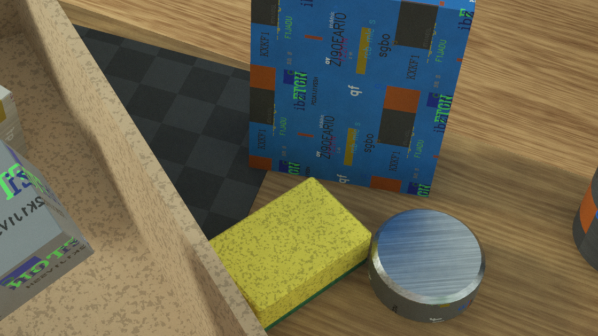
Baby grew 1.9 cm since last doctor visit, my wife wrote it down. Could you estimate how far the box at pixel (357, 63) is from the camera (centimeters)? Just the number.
70.6
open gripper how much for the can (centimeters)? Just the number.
8.3
